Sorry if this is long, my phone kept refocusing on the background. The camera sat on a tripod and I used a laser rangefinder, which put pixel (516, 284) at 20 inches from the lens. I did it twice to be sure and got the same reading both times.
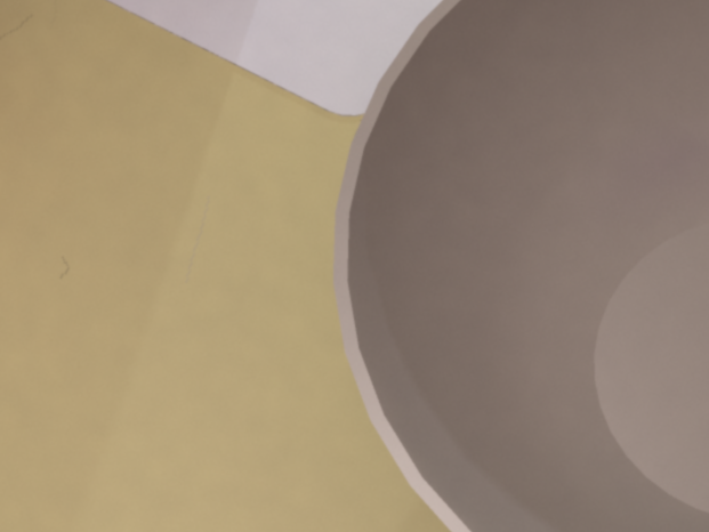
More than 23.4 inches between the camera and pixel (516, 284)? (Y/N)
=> N
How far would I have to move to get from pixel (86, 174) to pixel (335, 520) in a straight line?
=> 3.2 inches
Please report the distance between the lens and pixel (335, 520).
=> 19.7 inches
